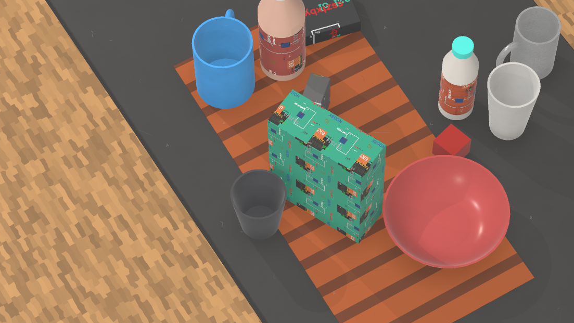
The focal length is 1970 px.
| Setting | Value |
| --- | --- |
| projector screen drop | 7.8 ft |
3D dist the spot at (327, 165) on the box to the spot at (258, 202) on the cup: 0.6 ft
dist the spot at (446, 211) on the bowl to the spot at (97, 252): 3.6 ft
